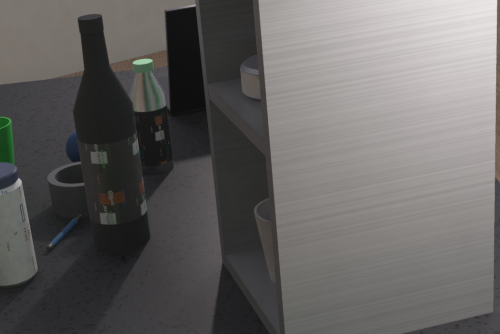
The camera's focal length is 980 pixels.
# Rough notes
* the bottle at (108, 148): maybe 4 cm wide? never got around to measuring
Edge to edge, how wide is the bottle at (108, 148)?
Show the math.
Distance from the camera ≈ 122.3 cm
Edges: (76, 137), (136, 128)
Apparent size = √((136 - 76)² + (137 - 128)²) = 61 px
Actual size = distance from the camera · apparent size / focal length = 122.3 · 61 / 980 = 7.6 cm
